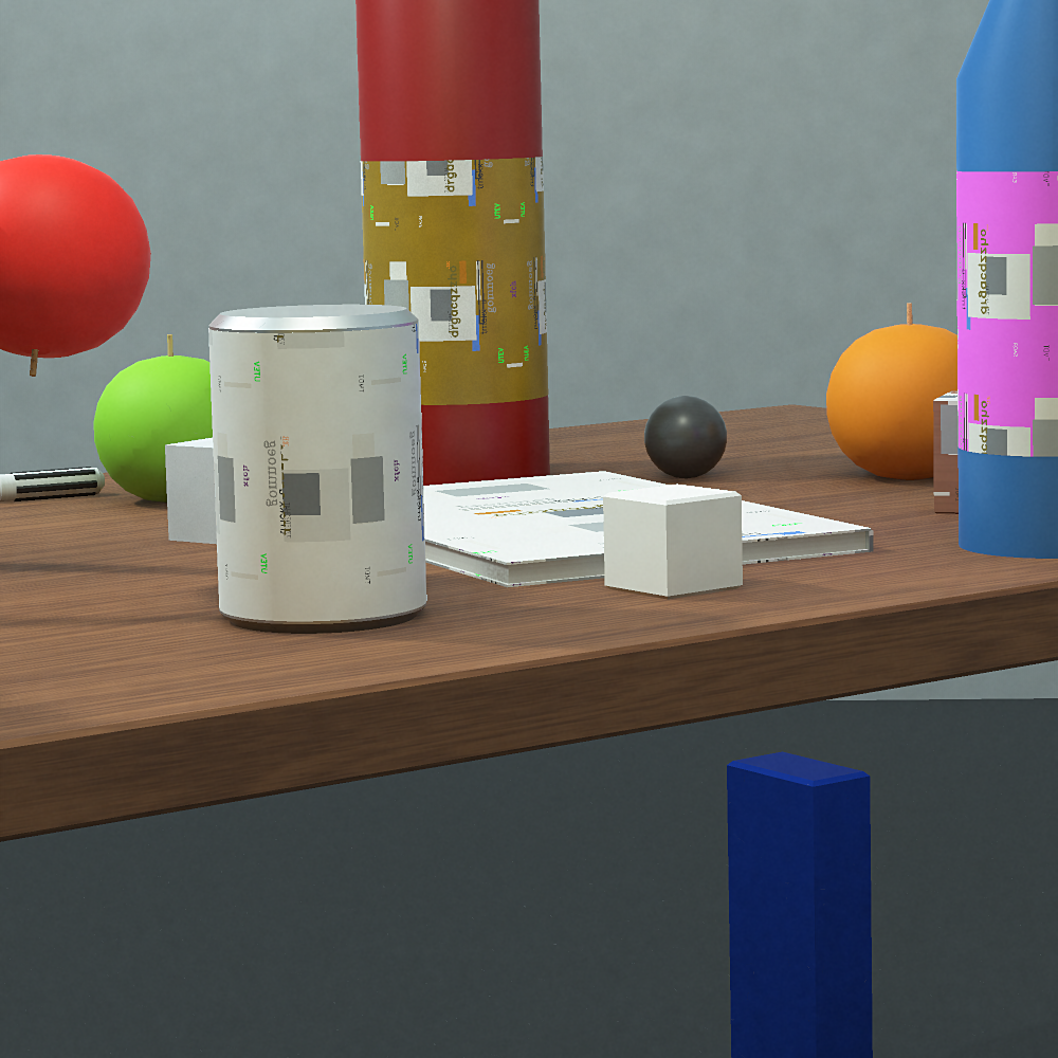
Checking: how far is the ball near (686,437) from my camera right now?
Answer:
146.7 cm
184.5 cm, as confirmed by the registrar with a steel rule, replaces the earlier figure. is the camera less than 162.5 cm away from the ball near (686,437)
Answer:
no
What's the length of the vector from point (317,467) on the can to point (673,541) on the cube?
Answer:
18 cm
